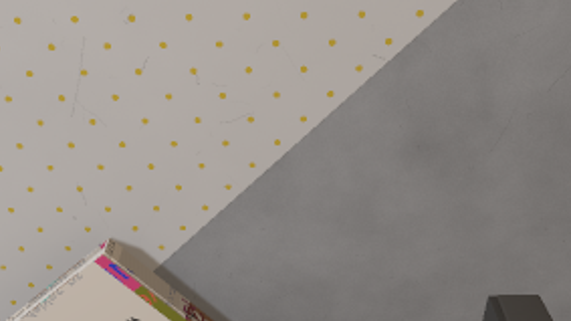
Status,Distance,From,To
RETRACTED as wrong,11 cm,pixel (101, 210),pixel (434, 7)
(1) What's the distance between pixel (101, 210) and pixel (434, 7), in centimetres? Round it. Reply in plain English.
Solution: It comes to 17 cm.
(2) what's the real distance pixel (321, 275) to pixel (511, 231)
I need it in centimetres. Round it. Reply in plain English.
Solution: 9 cm or so.
